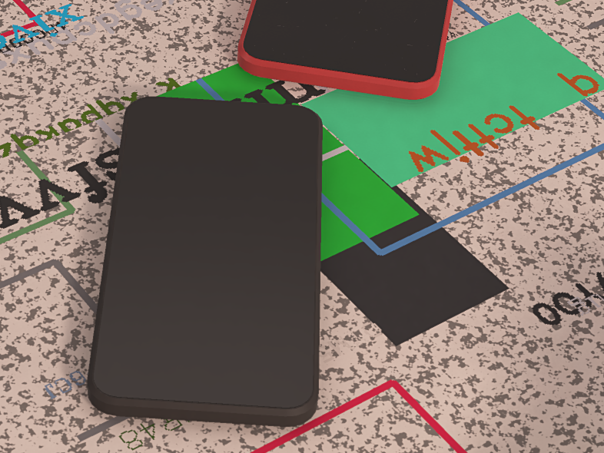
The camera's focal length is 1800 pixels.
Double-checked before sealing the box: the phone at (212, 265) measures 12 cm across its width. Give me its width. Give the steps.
Physical size = 12.0 cm (your figure)
No estimate is needed, so the answer is 12.0 cm.
